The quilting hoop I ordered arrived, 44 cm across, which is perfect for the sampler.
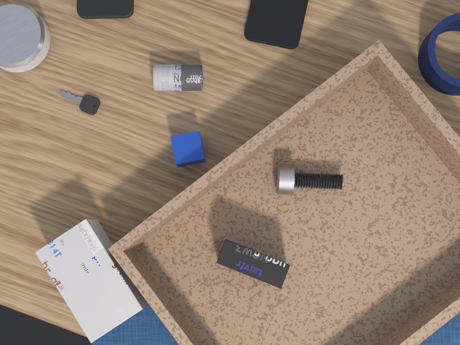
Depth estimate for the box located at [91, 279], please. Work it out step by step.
Real size ≈ 12.4 cm
Edges: (64, 233), (120, 323)
Size in pixels = √((120 - 64)² + (323 - 233)²) = 106 px
Focal length ≈ 700 px
Distance from the camera = focal length · real size / size in pixels = 700 · 12.4 / 106 = 81.9 cm
